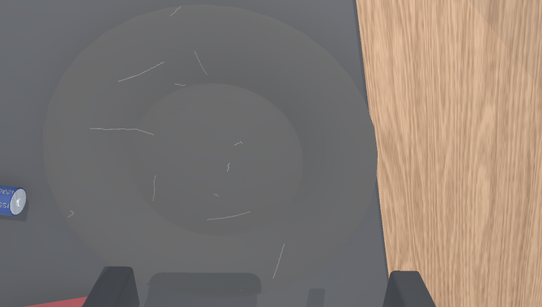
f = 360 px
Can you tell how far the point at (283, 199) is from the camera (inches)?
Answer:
around 7.5 inches
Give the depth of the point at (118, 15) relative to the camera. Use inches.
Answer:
around 6 inches
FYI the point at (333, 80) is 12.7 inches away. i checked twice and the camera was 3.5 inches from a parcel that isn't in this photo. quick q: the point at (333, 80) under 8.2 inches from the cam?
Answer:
no
